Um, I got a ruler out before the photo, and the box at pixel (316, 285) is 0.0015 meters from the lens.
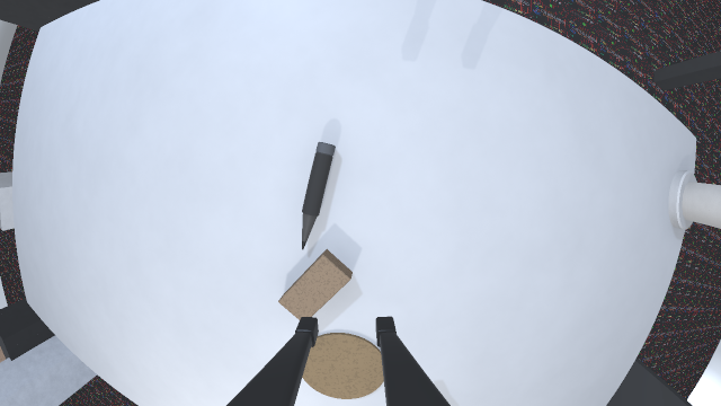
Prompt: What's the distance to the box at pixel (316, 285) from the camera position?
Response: It looks closer to 0.244 meters, so I'd double-check that 0.0015 meters.

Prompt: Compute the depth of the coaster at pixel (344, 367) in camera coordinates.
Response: about 0.271 meters

